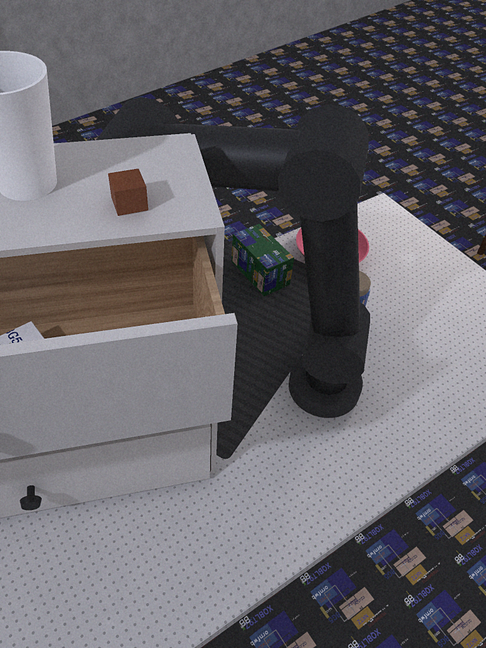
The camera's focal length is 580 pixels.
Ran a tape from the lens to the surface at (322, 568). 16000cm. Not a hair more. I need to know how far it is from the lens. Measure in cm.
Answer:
It looks closer to 171.8cm, so I'd double-check that 16000cm.
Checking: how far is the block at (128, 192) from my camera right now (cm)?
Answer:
Approximately 52.5cm.
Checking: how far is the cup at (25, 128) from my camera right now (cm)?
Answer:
Approximately 49.2cm.
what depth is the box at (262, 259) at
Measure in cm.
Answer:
Approximately 112.7cm.
